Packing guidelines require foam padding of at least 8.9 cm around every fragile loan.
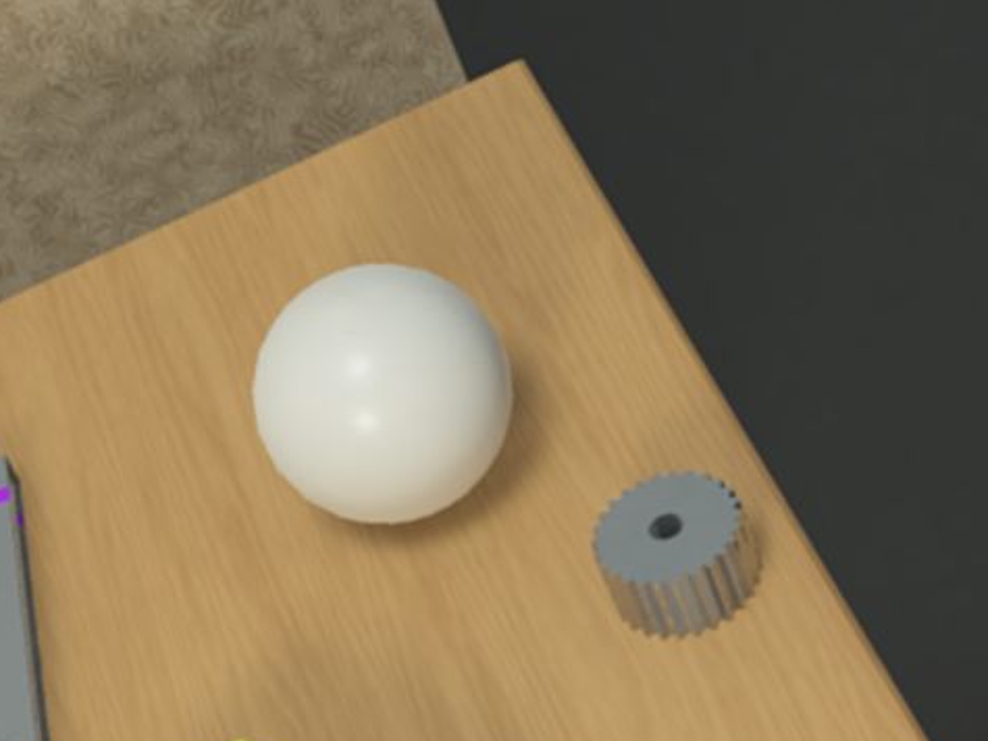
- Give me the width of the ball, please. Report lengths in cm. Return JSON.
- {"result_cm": 6.5}
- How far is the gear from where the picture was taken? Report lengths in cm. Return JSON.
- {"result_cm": 80.7}
